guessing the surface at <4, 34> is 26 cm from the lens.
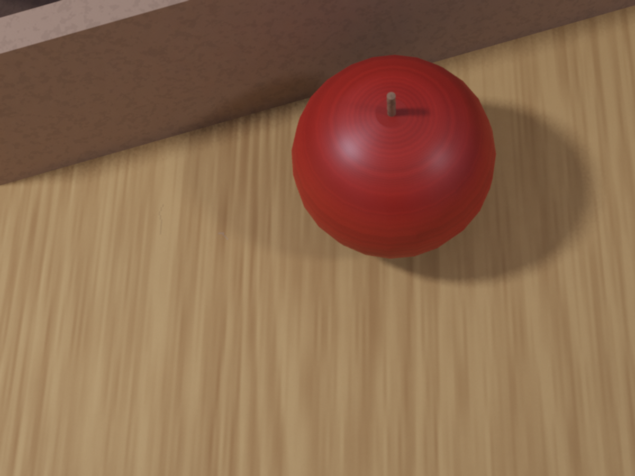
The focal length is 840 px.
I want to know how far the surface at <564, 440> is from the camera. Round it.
27 cm.
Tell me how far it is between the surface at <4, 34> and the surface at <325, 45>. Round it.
10 cm.
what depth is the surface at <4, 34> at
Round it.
25 cm.
